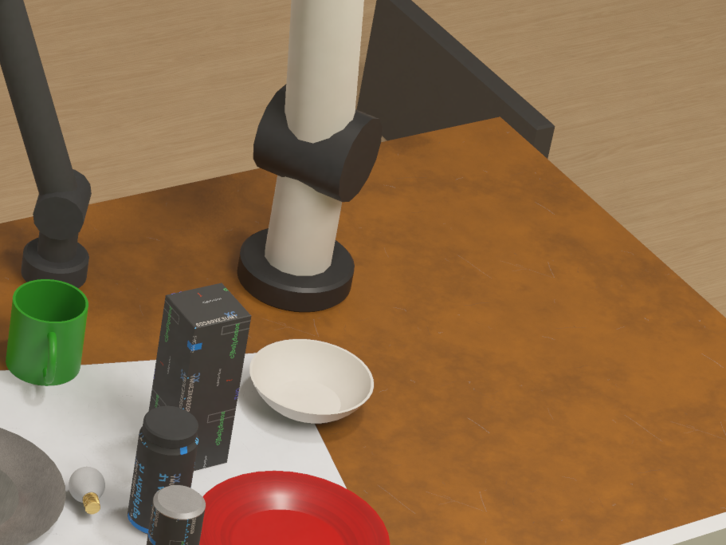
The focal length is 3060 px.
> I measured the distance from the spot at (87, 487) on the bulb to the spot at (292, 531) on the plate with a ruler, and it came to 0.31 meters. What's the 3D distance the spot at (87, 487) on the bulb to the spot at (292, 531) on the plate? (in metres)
0.31
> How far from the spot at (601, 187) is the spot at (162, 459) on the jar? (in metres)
3
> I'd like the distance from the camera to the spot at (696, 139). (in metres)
7.49
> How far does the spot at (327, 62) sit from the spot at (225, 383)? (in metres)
0.55
